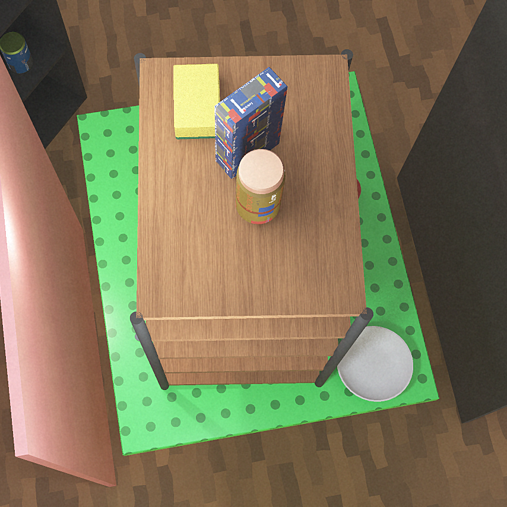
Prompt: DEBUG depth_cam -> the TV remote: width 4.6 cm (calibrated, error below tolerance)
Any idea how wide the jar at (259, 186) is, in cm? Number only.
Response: 6.1

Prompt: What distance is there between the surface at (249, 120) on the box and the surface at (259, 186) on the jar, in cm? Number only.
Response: 8.6

